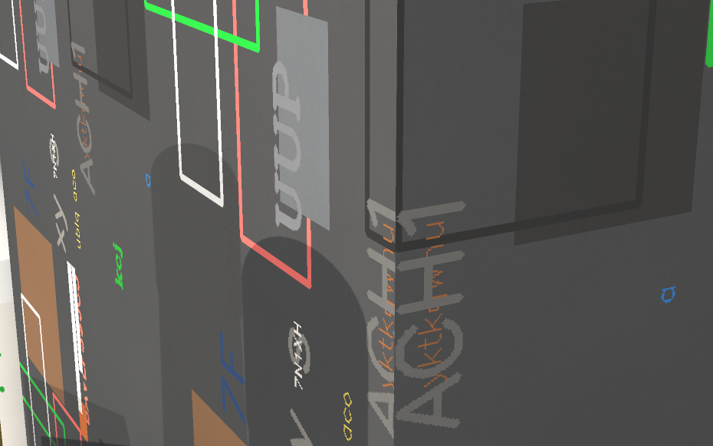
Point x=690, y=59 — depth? 156 mm
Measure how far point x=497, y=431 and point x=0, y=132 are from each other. 191 mm
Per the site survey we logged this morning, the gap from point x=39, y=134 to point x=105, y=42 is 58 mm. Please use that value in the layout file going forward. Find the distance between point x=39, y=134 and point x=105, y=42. 58 mm
